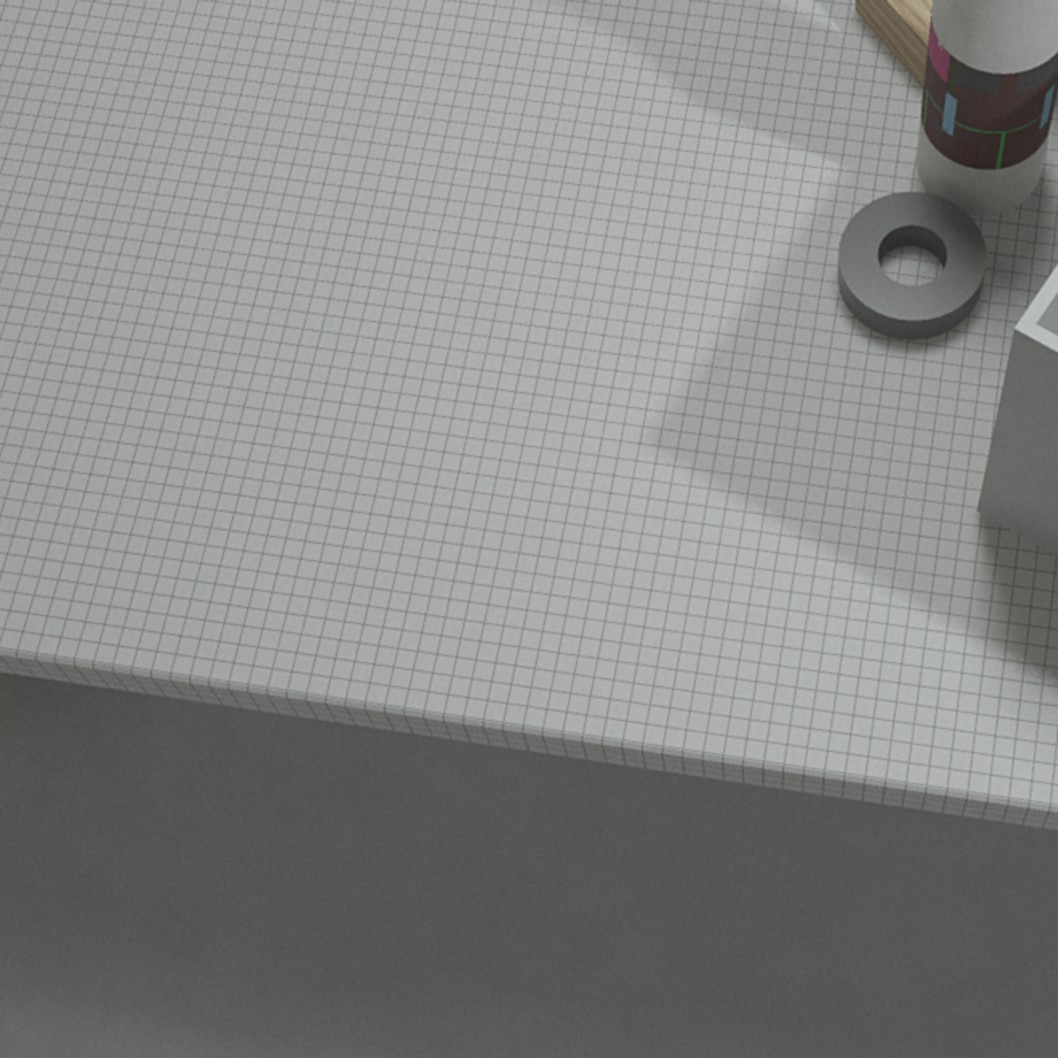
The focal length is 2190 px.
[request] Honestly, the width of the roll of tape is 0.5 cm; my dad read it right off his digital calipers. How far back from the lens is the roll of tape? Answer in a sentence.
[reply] It's roughly 101.6 cm from the lens.
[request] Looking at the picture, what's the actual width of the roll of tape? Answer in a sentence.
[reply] That 0.5 cm doesn't fit this picture. I'd estimate 6.7 cm.
